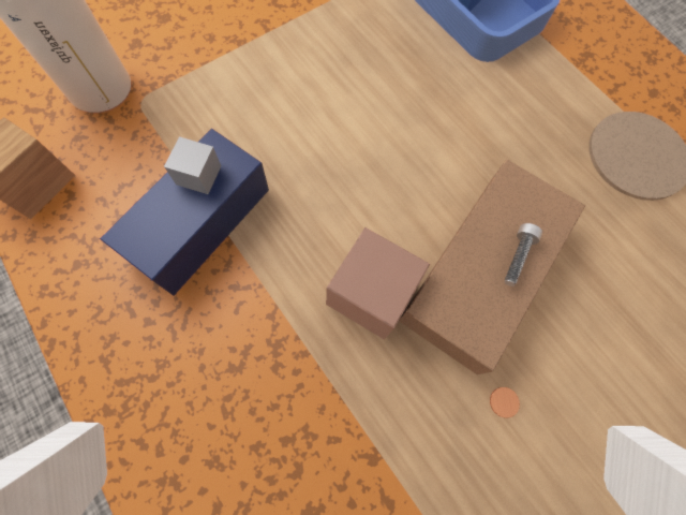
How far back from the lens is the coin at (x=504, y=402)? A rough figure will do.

30 cm

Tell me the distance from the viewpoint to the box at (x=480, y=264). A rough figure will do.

30 cm

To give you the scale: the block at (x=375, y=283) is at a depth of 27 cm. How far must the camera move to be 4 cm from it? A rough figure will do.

23 cm

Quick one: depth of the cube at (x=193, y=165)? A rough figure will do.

27 cm

